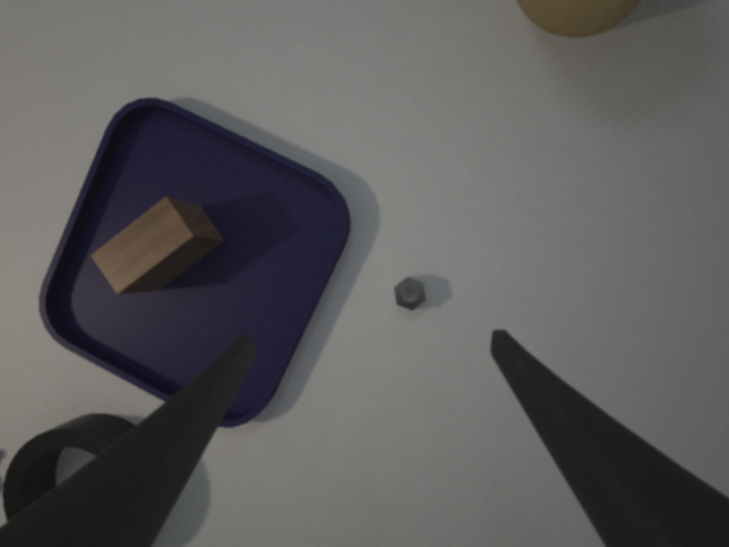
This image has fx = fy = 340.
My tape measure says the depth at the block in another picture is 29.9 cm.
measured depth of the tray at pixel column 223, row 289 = 23.9 cm
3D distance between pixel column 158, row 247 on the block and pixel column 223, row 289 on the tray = 4.9 cm
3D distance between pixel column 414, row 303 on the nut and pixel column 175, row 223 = 15.3 cm
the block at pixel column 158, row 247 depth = 20.7 cm
